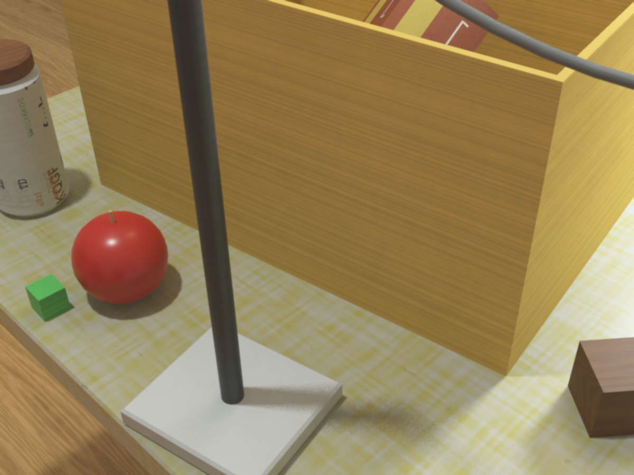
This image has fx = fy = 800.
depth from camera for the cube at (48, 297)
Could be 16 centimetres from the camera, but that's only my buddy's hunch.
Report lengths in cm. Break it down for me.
Physical size ≈ 2.9 cm
Endpoints: (31, 306), (65, 289)
Apparent size = √((65 - 31)² + (306 - 289)²) = 38 px
Distance from the camera = focal length × physical size / apparent size = 800 × 2.9 / 38 = 61.1 cm
